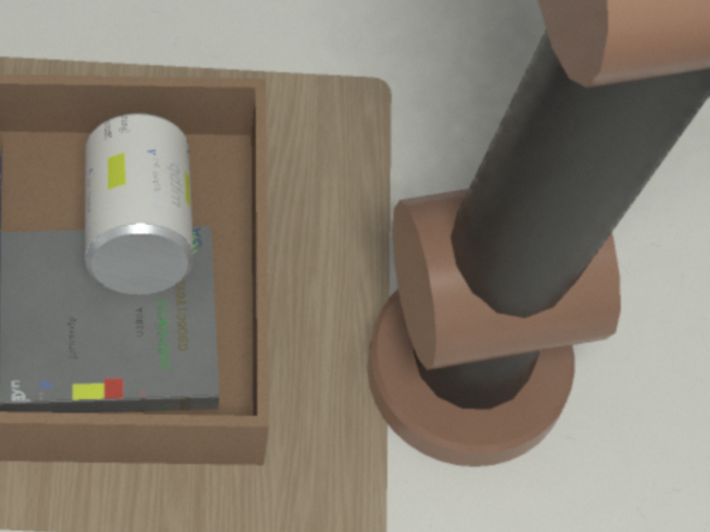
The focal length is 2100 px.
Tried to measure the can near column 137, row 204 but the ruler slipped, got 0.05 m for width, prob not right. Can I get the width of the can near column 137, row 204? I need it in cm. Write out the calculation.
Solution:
Distance: about 143.8 cm
Opposite edges: (85, 203), (190, 203)
Size in pixels = 190 - 85 = 105 px
Physical size = distance * size in pixels / focal length = 143.8 * 105 / 2100 = 7.2 cm
